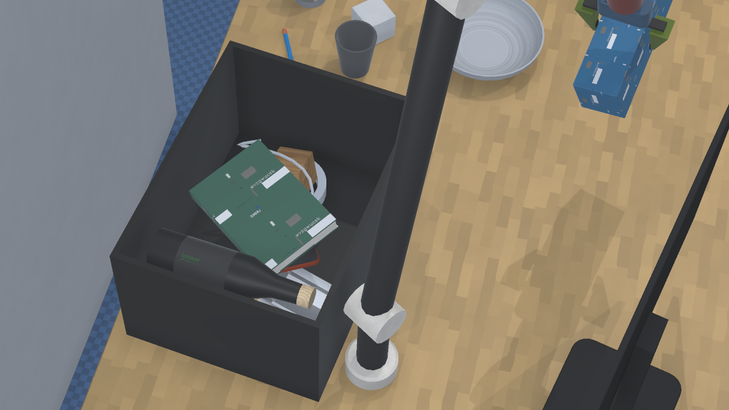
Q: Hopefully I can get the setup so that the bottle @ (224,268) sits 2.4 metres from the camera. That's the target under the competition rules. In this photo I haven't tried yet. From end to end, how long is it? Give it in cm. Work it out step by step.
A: Depth ≈ 201.1 cm
Edge pixels: (151, 243), (314, 298)
Apparent size = √((314 − 151)² + (298 − 243)²) = 172 px
Focal length ≈ 1490 px
Real size = depth × apparent size / focal length = 201.1 × 172 / 1490 = 23.2 cm
